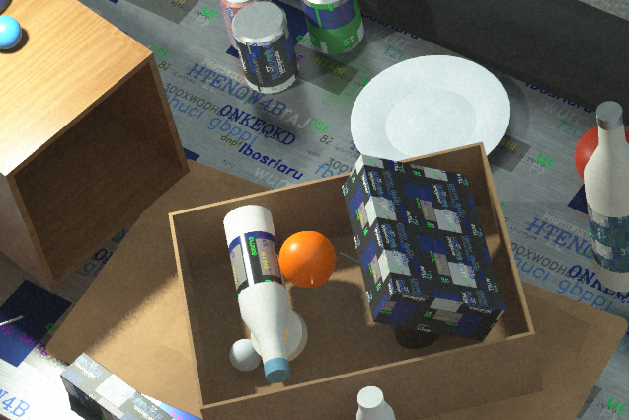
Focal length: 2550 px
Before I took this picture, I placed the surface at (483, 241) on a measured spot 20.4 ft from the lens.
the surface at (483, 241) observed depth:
20.4 ft
